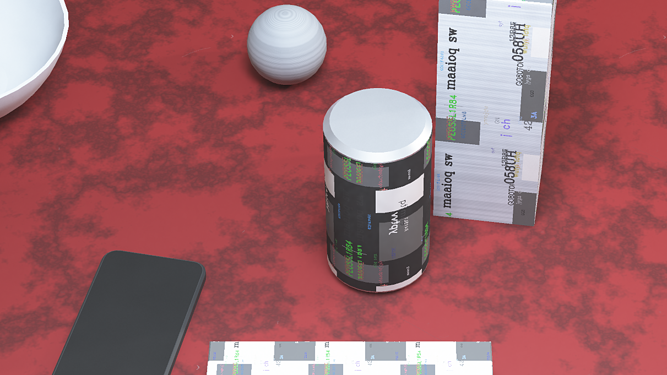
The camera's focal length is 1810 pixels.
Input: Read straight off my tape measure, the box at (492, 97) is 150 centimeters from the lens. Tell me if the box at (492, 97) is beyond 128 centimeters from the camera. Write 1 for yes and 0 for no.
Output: 1
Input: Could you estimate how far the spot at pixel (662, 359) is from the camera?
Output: 148.5 centimeters
